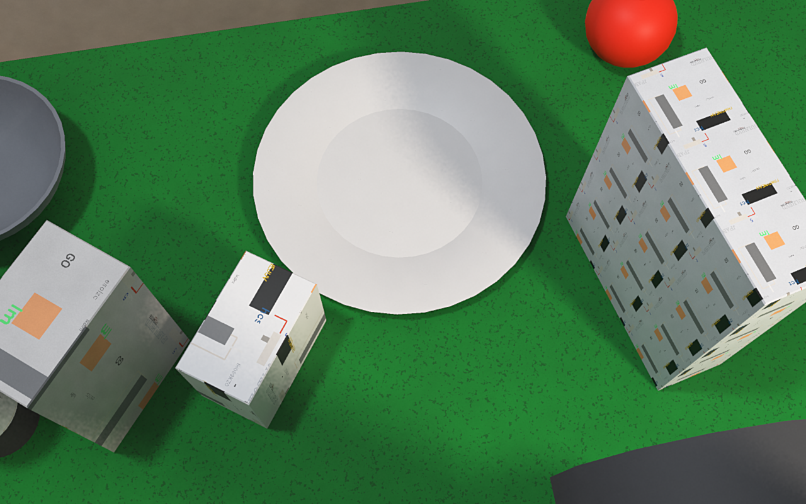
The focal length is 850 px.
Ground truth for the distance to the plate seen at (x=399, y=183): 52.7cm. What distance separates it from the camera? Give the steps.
Distance from the camera = 52.7 cm, as given
So the depth is 52.7 cm.
